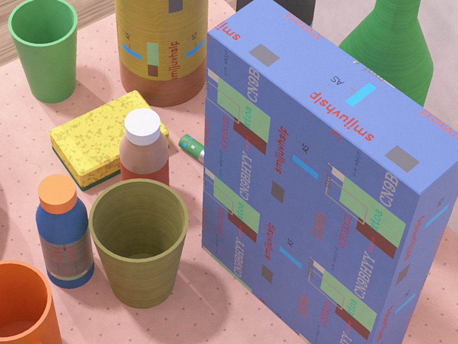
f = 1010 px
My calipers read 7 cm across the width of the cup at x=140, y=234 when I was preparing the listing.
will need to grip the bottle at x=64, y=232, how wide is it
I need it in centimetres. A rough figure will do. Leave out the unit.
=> 4
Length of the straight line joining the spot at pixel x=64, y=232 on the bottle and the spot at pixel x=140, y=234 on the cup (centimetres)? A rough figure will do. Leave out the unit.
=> 8
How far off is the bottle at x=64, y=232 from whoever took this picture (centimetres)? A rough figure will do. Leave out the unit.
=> 76
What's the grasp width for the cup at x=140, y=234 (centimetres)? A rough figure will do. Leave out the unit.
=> 7
